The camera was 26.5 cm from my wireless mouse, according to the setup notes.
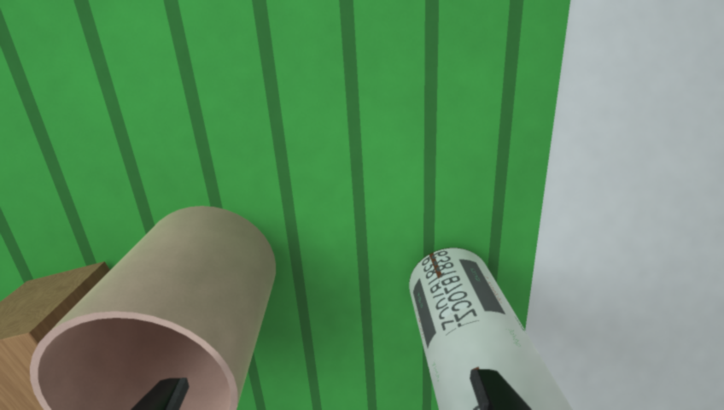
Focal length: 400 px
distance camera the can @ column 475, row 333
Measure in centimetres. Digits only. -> 18.3
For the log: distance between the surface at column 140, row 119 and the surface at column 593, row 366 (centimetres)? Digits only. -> 35.8
